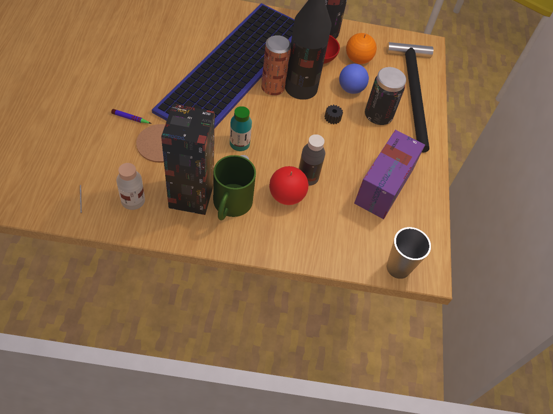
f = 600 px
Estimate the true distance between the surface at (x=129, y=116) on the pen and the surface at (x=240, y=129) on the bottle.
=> About 9.7 in.
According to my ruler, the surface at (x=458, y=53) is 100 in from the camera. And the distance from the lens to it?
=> 100 in.
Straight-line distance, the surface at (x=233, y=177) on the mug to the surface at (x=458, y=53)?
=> About 67.6 in.
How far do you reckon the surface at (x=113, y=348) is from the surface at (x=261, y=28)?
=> About 38.3 in.
